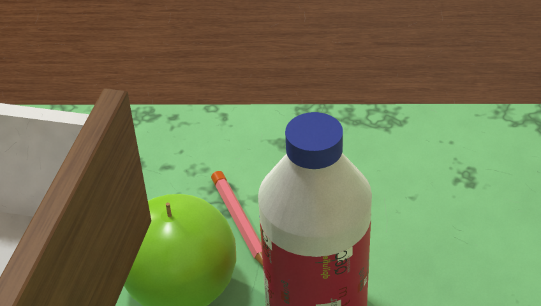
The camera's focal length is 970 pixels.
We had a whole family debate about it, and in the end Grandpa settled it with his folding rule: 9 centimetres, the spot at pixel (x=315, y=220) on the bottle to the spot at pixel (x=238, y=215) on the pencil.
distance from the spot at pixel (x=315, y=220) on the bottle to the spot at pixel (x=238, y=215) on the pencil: 9 centimetres
